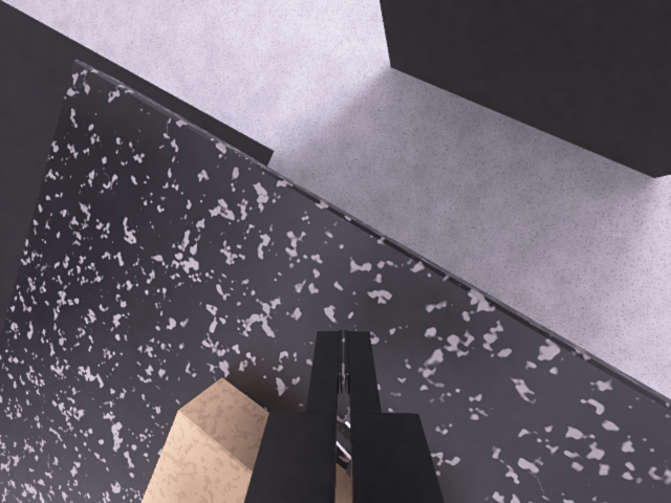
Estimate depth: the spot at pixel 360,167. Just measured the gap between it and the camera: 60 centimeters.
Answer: 60 centimeters
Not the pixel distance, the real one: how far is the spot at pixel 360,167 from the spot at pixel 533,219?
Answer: 35.7 centimeters
